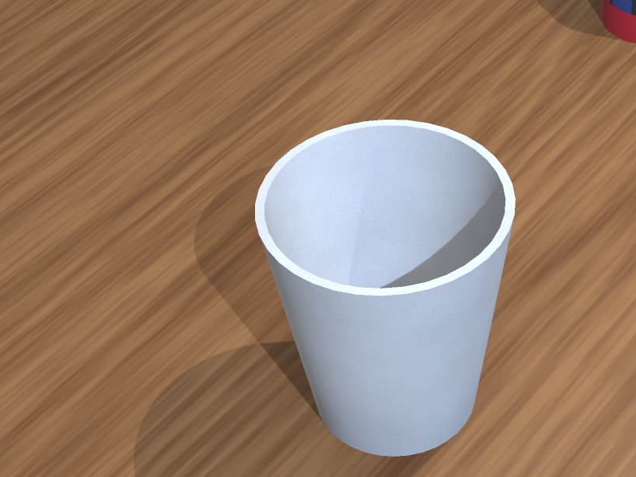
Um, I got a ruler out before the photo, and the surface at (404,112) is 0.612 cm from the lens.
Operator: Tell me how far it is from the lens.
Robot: About 0.612 m, going by the photo. Is 0.612 cm a typo?
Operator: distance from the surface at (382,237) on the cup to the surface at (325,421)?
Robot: About 0.067 m apart.
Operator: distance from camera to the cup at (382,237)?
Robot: It's about 0.489 m away.
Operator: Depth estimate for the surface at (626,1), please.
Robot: Maybe 0.624 m.
